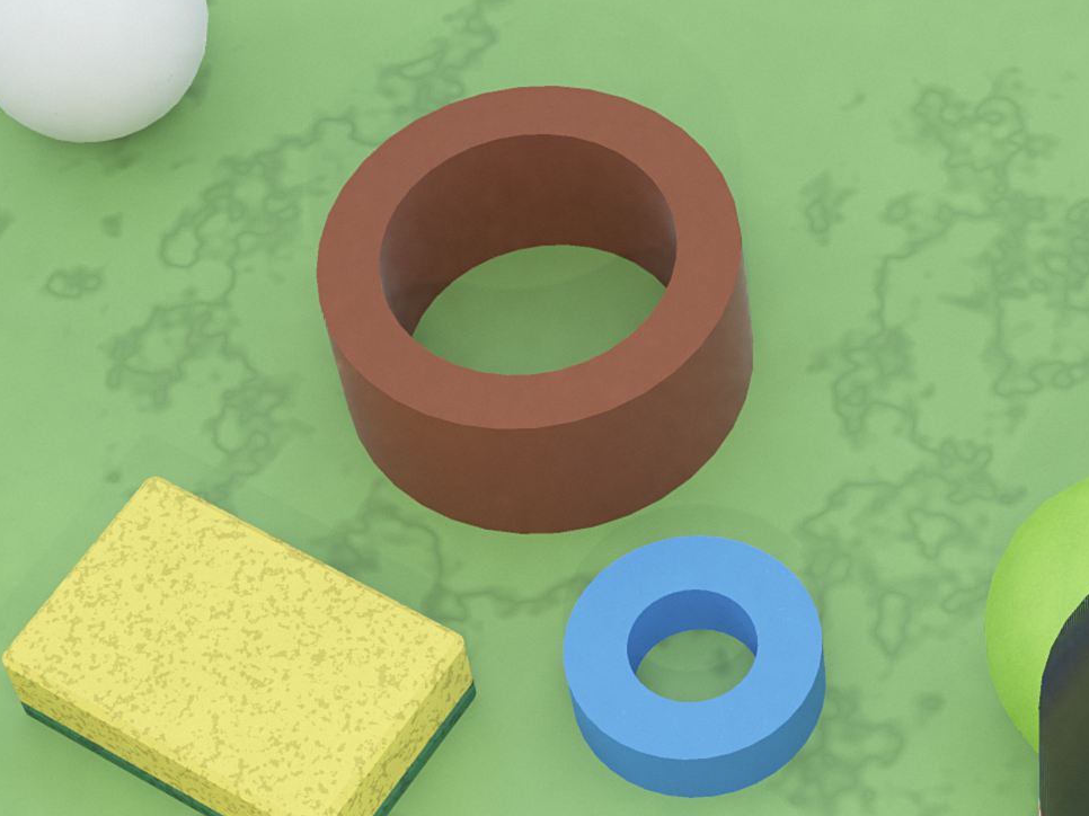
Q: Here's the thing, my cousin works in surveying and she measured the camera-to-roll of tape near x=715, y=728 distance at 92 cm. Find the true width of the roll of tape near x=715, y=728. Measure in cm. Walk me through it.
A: Depth: about 92.0 cm (your figure)
Endpoints: (571, 693), (821, 640)
Span in the image = sqrt((821 - 571)^2 + (693 - 640)^2) = 256 px
Focal length: about 3800 px
Real span = depth * span in the image / focal length = 92.0 * 256 / 3800 = 6.2 cm
